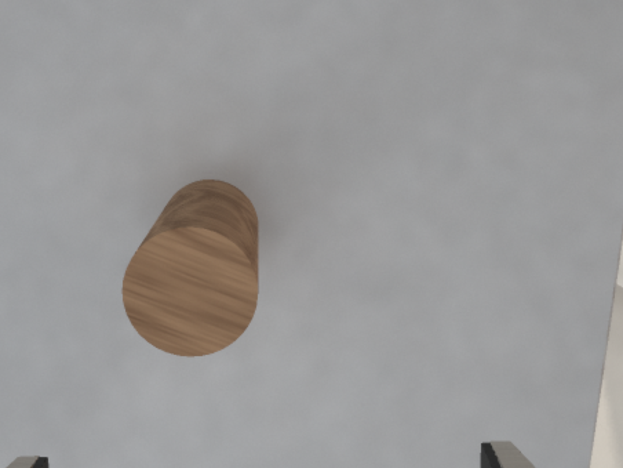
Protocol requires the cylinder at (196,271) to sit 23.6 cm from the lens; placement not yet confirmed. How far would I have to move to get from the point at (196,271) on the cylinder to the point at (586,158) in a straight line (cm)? 17.3 cm.
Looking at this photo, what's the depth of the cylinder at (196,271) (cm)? 21.8 cm.
